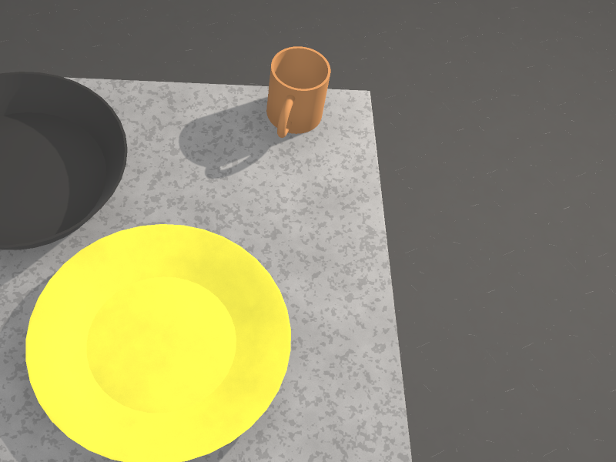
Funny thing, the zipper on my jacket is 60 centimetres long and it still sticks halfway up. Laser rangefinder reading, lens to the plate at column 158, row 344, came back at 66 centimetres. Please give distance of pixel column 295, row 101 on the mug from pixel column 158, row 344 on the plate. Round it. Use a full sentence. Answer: The vector from pixel column 295, row 101 on the mug to pixel column 158, row 344 on the plate has a length of 27 centimetres.
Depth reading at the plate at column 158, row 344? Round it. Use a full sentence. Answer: In camera coordinates, the plate at column 158, row 344 has a depth of 66 centimetres.
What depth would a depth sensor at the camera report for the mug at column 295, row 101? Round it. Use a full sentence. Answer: The camera depth at the mug at column 295, row 101 is 76 centimetres.
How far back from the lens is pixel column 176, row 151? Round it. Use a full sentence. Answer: The z-distance from the camera to pixel column 176, row 151 is 77 centimetres.
